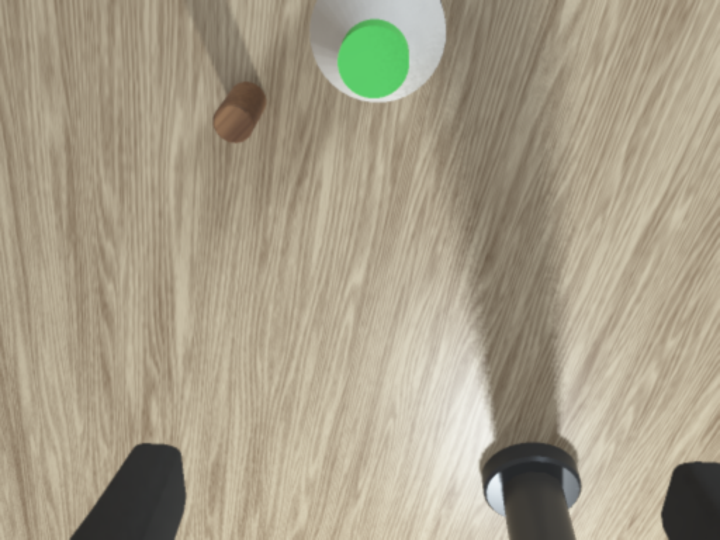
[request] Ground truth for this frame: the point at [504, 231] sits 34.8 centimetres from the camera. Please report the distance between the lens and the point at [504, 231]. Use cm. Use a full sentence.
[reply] The range from the camera to the point at [504, 231] is 34.8 centimetres.
